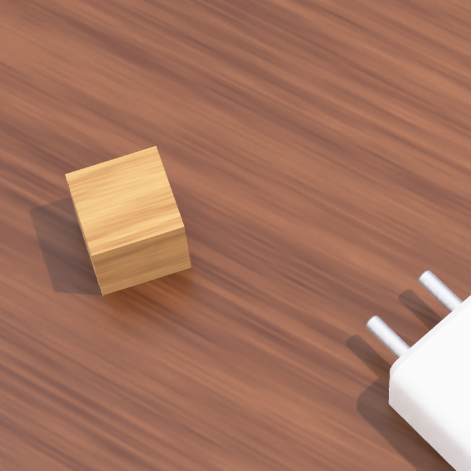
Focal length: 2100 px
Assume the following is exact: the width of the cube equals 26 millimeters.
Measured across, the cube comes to 26 millimeters.
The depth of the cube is 556 millimeters.
